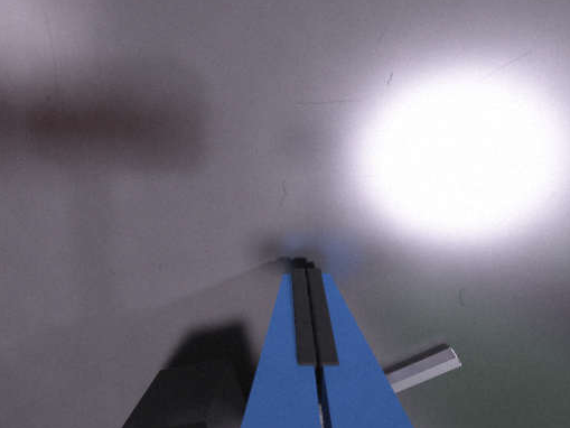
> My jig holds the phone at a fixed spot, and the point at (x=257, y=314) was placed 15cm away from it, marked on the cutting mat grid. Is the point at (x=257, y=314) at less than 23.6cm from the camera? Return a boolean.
true
